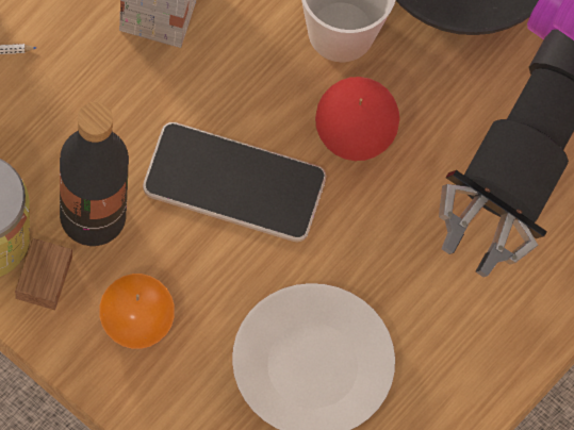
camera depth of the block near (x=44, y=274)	3.67 meters
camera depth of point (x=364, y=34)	3.71 meters
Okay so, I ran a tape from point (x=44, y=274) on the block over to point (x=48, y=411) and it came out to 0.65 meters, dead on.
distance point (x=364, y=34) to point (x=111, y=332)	0.35 meters
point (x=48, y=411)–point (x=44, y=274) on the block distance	0.65 meters
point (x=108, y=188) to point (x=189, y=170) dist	0.16 meters
